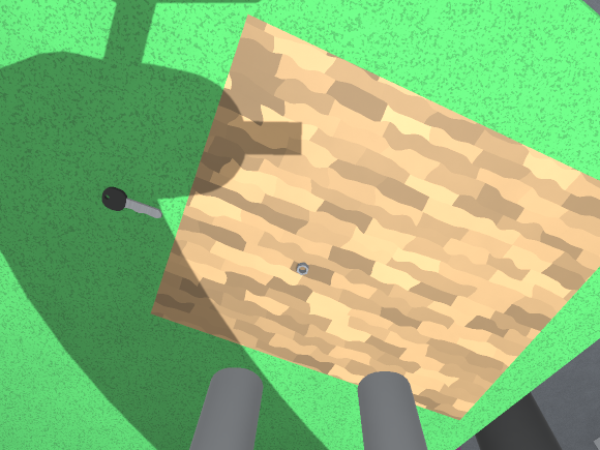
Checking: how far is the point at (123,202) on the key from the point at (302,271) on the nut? Going straight from the point at (123,202) on the key to the point at (302,271) on the nut covers 16.1 cm.
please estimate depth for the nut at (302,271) The range from the camera to the nut at (302,271) is 36.8 cm.
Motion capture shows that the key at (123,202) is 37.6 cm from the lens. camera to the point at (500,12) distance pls The range from the camera to the point at (500,12) is 29.6 cm.
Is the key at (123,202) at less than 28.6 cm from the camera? No.
